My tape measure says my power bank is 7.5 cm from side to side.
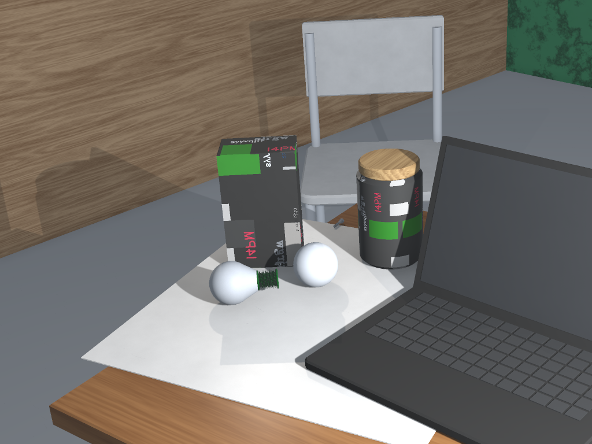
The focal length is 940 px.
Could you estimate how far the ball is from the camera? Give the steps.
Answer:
Actual size: about 5.5 cm
Endpoints: (293, 264), (337, 264)
Size in pixels = 337 - 293 = 44 px
Depth = focal length * actual size / size in pixels = 940 * 5.5 / 44 = 117.5 cm
